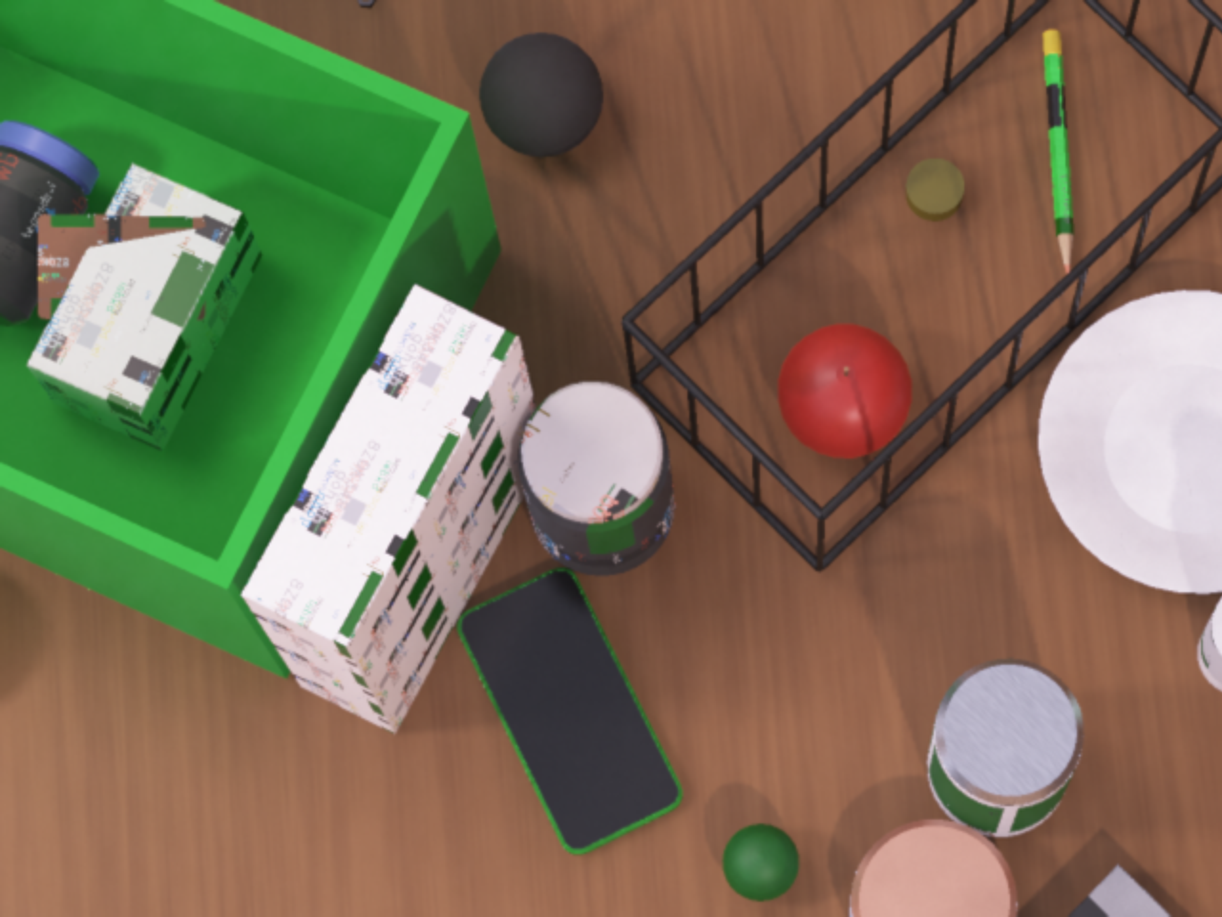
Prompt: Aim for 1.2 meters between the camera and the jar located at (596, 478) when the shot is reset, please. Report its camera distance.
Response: 1.88 meters.

